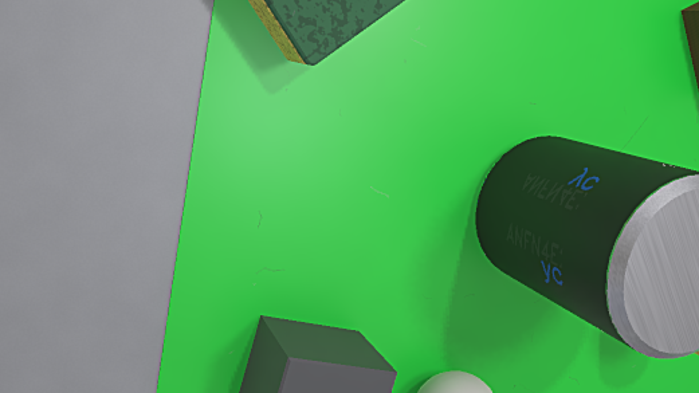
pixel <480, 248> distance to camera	38.8 centimetres
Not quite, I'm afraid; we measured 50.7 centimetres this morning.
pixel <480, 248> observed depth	50.7 centimetres
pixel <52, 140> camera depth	40.8 centimetres
